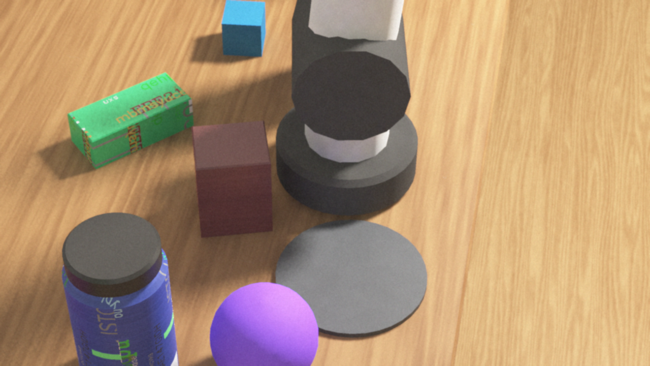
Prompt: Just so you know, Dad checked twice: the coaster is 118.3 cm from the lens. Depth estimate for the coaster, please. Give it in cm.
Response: 118.3 cm.

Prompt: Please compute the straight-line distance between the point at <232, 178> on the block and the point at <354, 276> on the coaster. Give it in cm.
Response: 14.3 cm.

